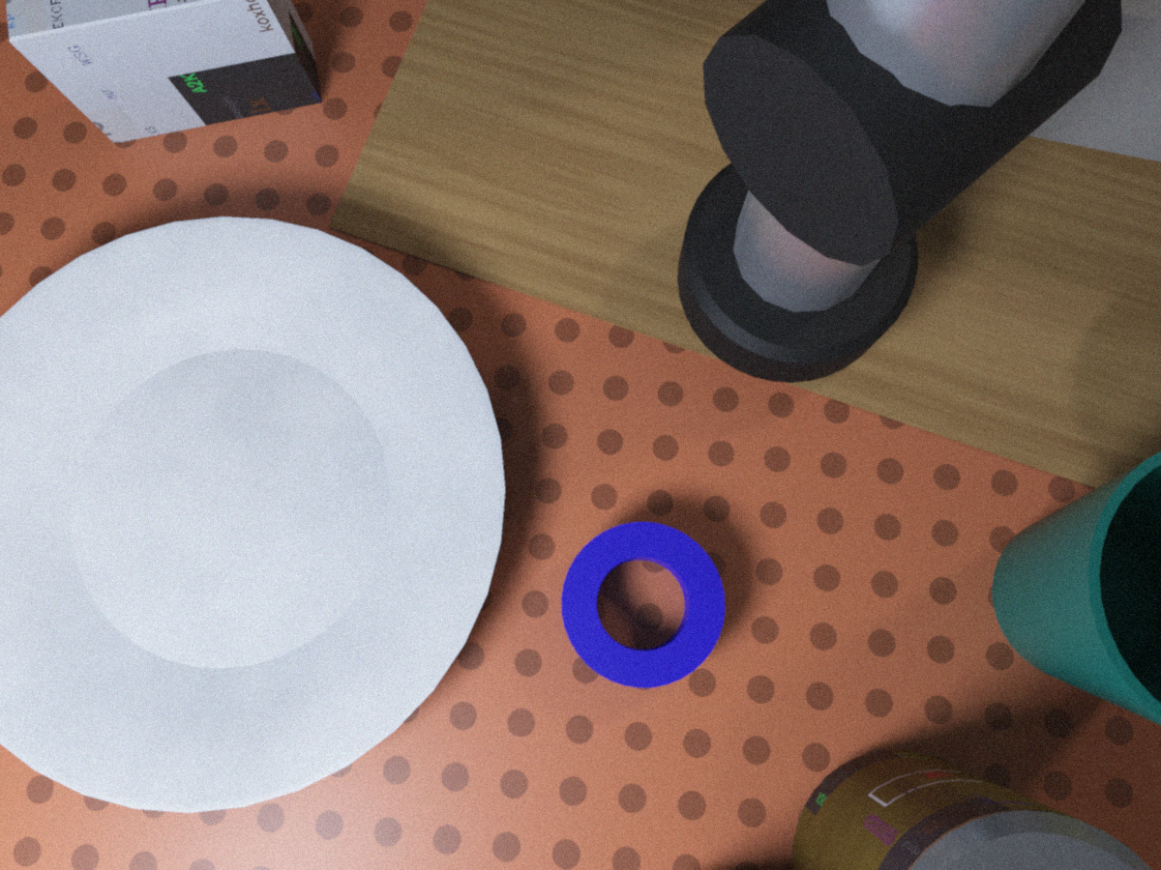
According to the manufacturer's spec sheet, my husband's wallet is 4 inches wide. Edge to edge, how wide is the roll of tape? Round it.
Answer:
Looks like 2 inches.
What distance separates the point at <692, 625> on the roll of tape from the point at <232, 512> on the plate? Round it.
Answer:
Close to 7 inches.
